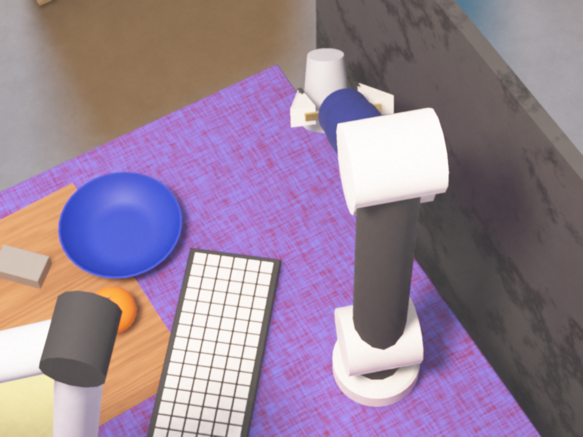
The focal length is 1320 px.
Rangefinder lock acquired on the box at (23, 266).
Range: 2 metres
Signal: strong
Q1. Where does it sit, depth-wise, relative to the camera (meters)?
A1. 2 metres, as you mentioned.

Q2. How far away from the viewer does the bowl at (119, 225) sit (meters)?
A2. Depth: 2.06 metres.

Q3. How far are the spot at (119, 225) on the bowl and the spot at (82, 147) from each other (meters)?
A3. Straight line: 1.23 metres.

